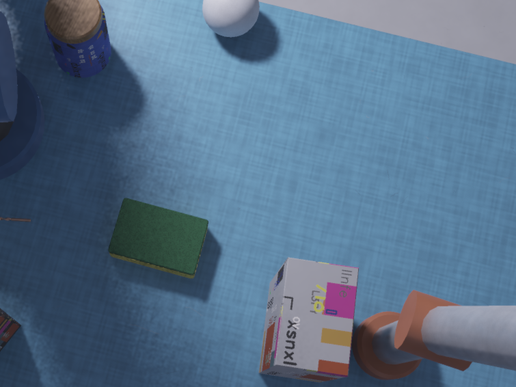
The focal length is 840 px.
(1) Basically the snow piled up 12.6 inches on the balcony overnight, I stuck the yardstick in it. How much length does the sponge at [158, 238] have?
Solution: 3.8 inches
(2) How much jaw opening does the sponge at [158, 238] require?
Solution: 2.6 inches
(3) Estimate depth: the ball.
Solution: 37.5 inches
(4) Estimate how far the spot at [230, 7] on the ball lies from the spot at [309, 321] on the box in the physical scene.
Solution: 15 inches
